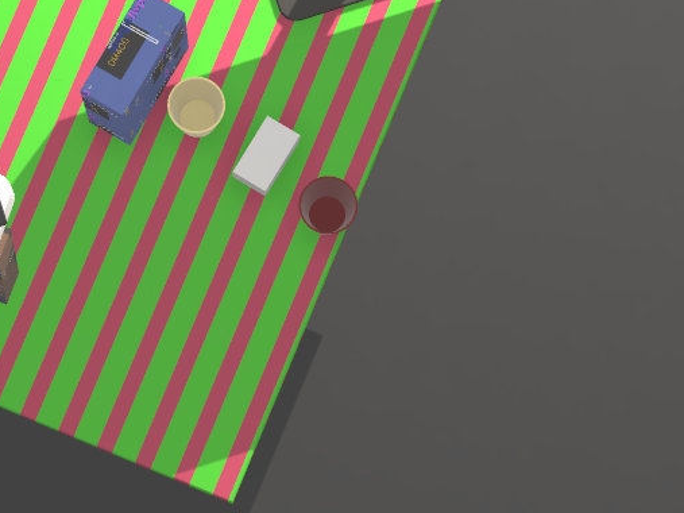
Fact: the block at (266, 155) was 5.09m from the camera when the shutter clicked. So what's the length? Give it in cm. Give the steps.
Distance from the camera = 509.0 cm (as stated)
Edges: (247, 186), (284, 126)
Apparent span = sqrt((284 - 247)^2 + (186 - 126)^2) = 70 px
Focal length: about 3170 px
Real span = distance from the camera * apparent span / focal length = 509.0 * 70 / 3170 = 11.2 cm
